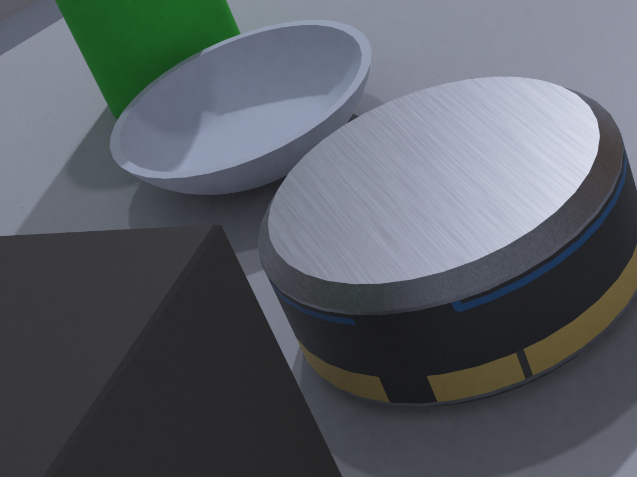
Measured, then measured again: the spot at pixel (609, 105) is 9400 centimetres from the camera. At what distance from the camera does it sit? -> It looks closer to 38.5 centimetres, so I'd double-check that 9400 centimetres.
